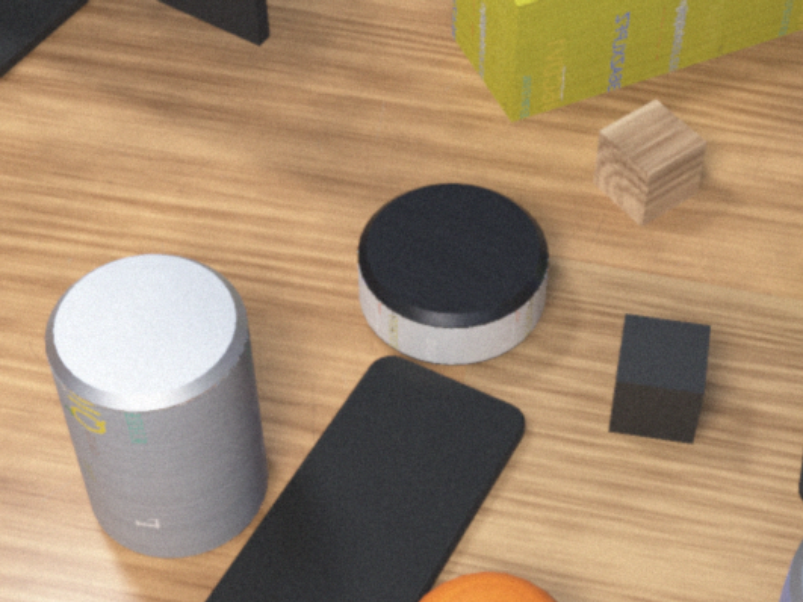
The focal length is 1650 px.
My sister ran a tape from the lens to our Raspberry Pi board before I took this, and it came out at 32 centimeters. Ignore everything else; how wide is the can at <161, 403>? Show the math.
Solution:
Depth ≈ 62.0 cm
Edge pixels: (66, 420), (256, 392)
Apparent span = √((256 - 66)² + (420 - 392)²) = 192 px
Real span = depth · apparent span / focal length = 62.0 · 192 / 1650 = 7.2 cm
